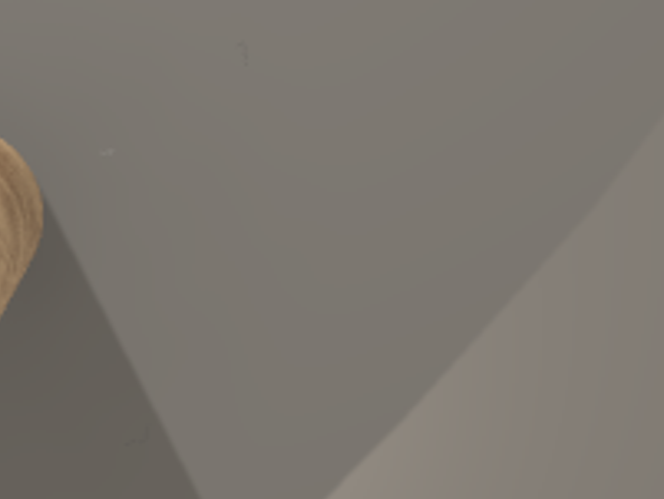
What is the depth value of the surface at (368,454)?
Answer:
The surface at (368,454) sits about 250 millimeters away.
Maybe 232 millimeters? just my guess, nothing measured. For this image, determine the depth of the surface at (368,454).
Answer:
About 250 millimeters from the camera.
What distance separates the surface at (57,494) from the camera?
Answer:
250 millimeters, roughly.
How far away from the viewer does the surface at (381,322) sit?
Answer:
Its depth is about 246 millimeters.
